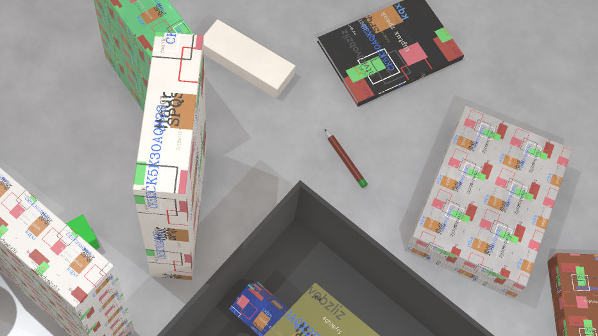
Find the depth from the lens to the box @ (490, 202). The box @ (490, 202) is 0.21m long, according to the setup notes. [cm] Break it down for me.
Real size ≈ 21.0 cm (your figure)
Edge pixels: (462, 276), (522, 128)
Size in pixels = √((522 − 462)² + (276 − 128)²) = 160 px
Focal length ≈ 950 px
Distance from the camera = focal length × real size / size in pixels = 950 × 21.0 / 160 = 124.7 cm
